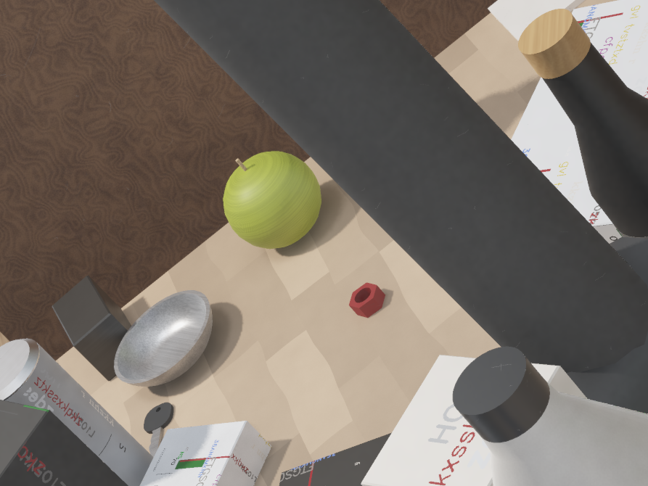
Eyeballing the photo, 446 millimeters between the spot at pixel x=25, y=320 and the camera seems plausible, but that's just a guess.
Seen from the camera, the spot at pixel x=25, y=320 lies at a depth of 1678 millimeters.
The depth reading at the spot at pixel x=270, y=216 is 1484 millimeters.
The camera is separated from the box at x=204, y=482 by 1344 millimeters.
